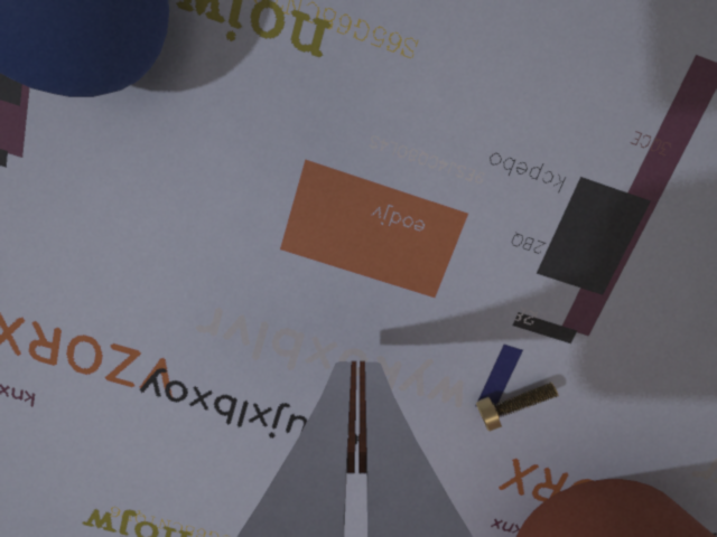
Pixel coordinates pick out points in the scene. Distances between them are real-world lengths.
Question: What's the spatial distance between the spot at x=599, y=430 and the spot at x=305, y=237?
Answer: Taking depth into account, the spot at x=599, y=430 and the spot at x=305, y=237 are 0.116 m apart.

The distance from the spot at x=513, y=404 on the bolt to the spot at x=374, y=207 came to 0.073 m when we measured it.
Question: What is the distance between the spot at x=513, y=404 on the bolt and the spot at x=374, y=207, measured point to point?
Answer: The 3D distance between the spot at x=513, y=404 on the bolt and the spot at x=374, y=207 comes to 0.073 m.

